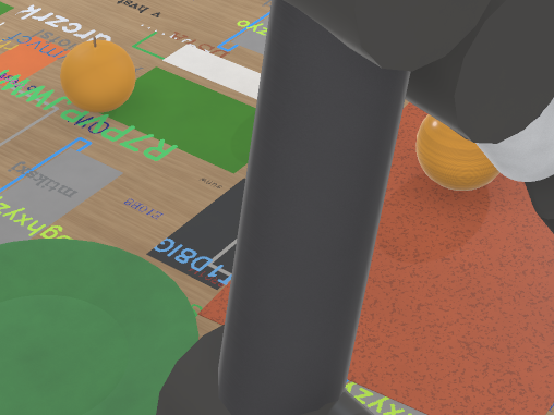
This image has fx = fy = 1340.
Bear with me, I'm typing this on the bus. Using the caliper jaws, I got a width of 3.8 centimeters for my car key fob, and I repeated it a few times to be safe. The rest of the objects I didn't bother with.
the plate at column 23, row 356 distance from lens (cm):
100.6
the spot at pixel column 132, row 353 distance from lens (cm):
100.7
